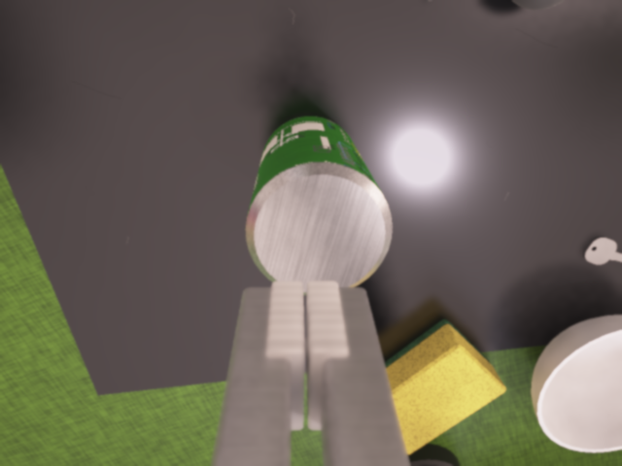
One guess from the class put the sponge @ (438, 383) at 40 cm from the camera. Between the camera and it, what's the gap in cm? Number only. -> 34
